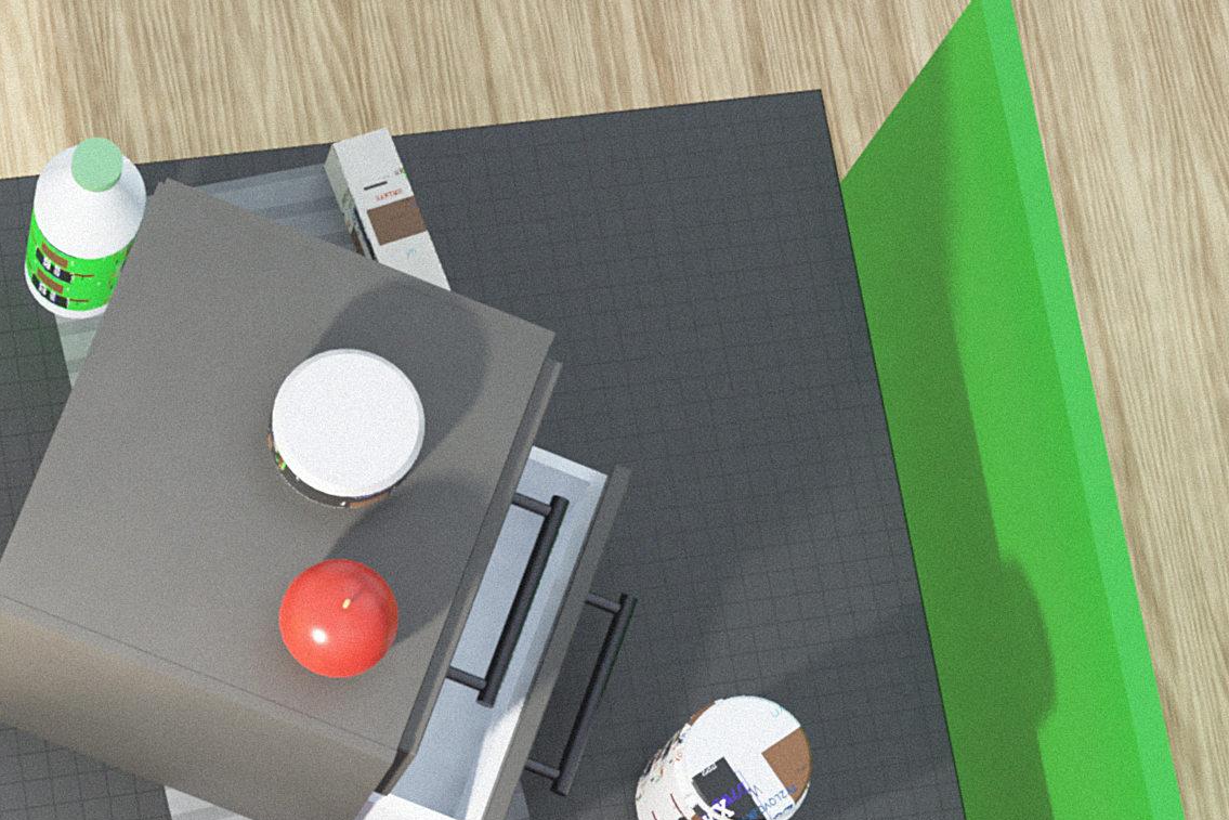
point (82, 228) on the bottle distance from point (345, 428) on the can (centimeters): 27
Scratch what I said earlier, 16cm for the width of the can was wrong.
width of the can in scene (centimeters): 8
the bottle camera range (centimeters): 247
